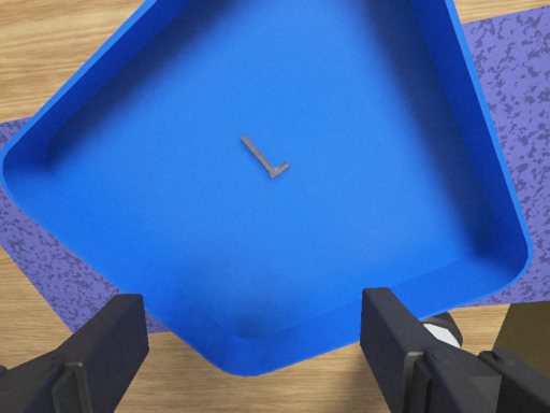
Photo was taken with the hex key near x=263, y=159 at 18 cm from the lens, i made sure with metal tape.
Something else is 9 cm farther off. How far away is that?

That comes to 27 cm.

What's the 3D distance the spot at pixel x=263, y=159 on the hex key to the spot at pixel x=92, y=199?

It comes to 12.9 cm.

